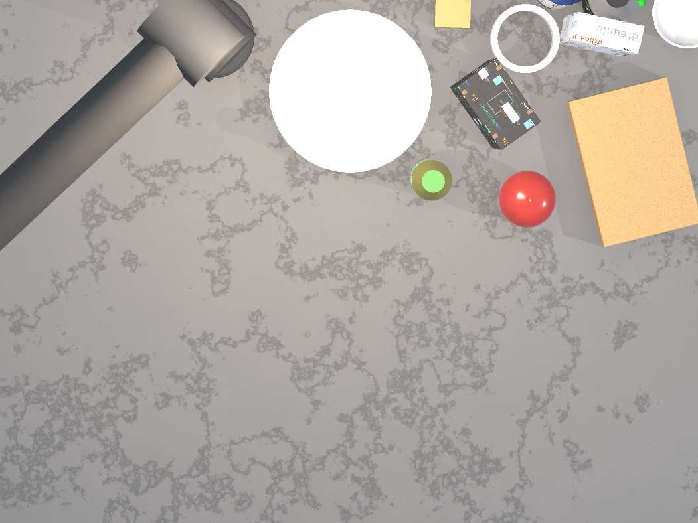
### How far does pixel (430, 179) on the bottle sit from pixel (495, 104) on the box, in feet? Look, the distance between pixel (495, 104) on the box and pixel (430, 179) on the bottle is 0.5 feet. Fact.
0.5 feet

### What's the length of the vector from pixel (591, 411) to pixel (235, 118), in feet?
2.4 feet

